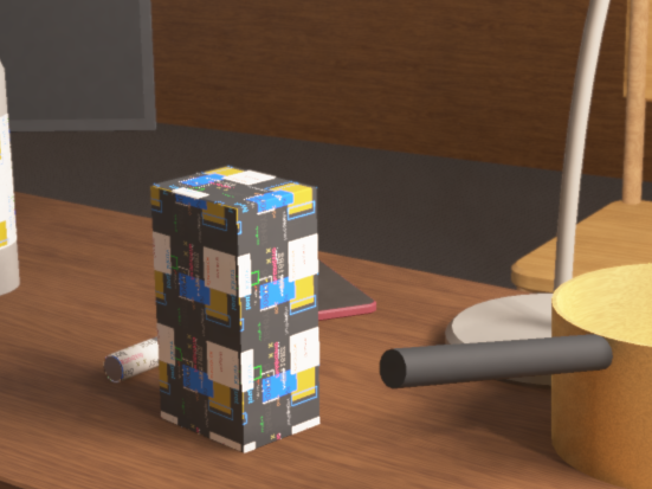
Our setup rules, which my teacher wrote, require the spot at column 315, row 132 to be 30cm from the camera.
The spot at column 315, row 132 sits 508cm from the camera.
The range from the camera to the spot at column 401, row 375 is 92cm.
